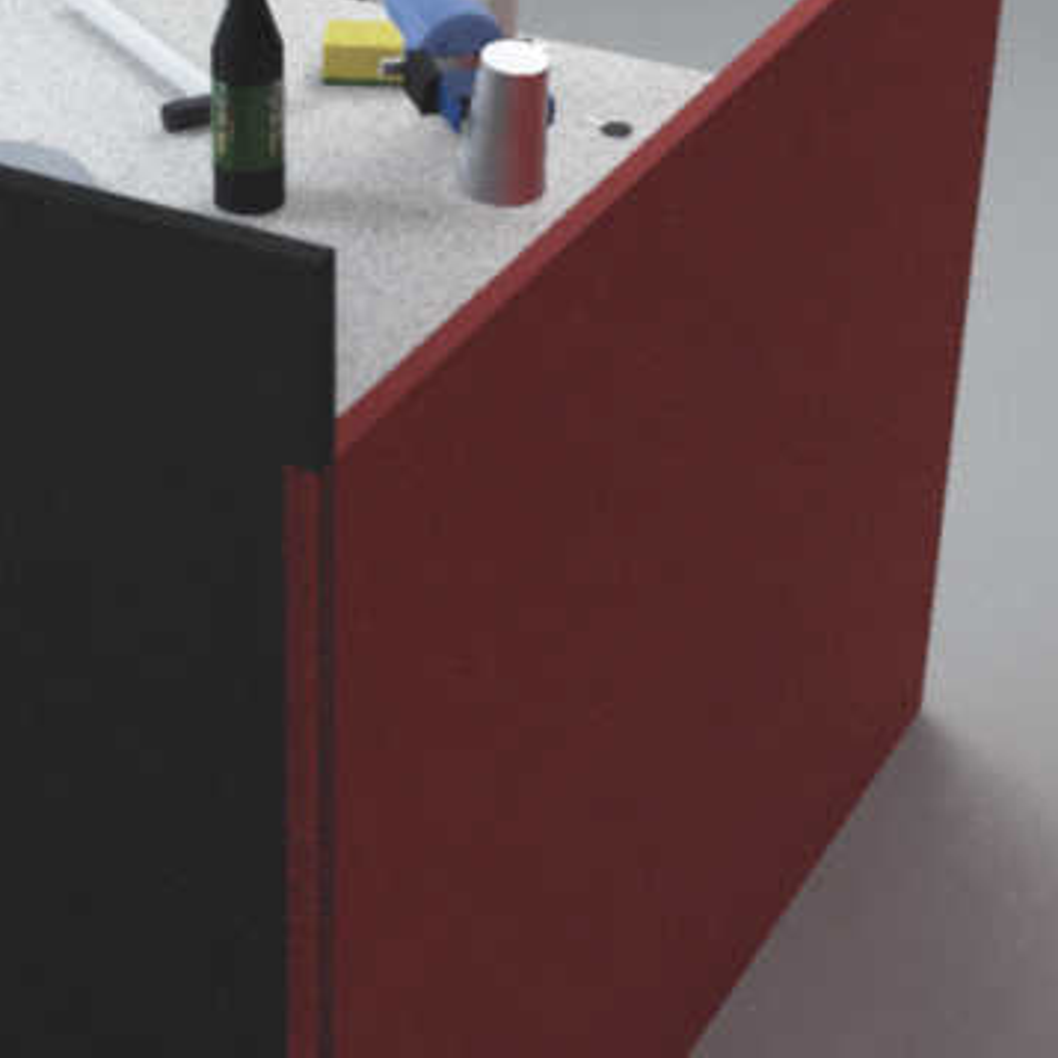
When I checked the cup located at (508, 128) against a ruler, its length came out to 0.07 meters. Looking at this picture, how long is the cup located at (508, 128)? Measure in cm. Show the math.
Real size ≈ 7.0 cm (as stated)
There's nothing to calculate: the length is 7.0 cm.
